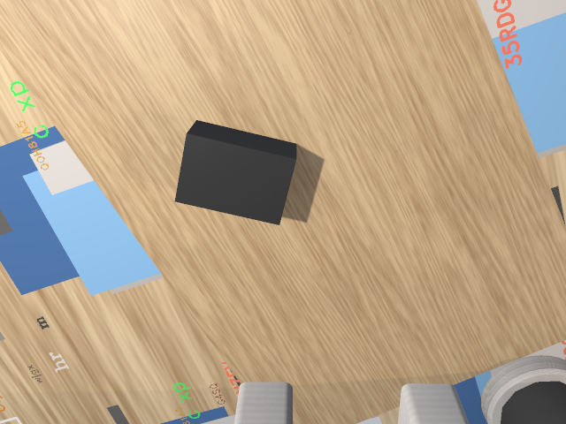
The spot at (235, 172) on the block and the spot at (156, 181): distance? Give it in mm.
77 mm
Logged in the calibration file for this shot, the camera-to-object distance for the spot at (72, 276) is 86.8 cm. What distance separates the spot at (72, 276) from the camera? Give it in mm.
868 mm
